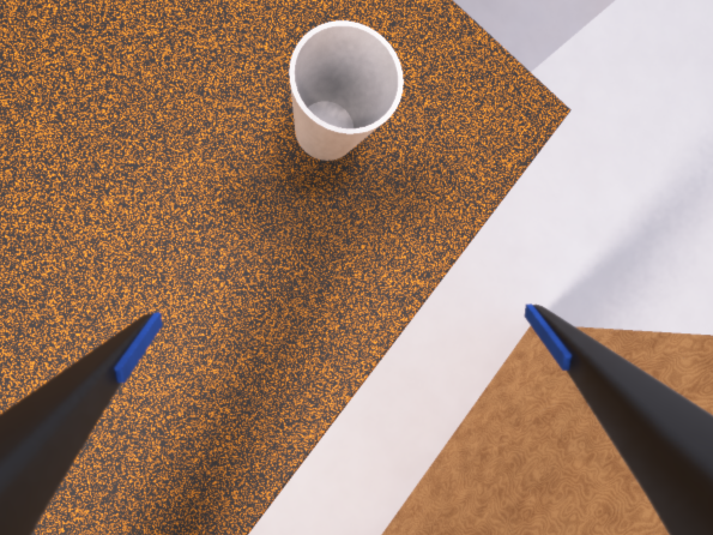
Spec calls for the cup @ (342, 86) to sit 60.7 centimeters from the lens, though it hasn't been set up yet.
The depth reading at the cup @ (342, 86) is 42.3 centimeters.
